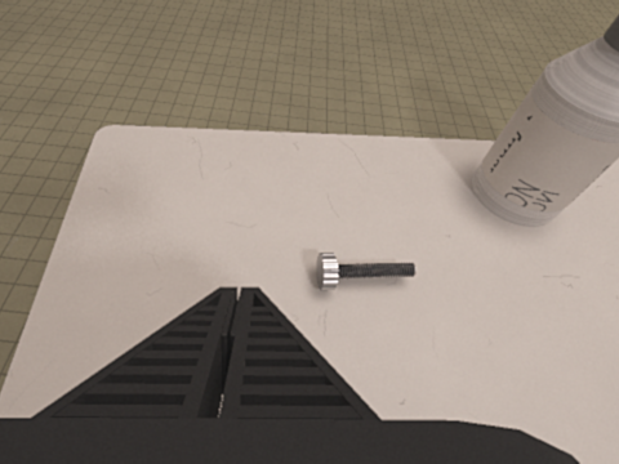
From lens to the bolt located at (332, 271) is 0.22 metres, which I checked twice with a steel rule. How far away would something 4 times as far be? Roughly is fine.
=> 0.88 metres
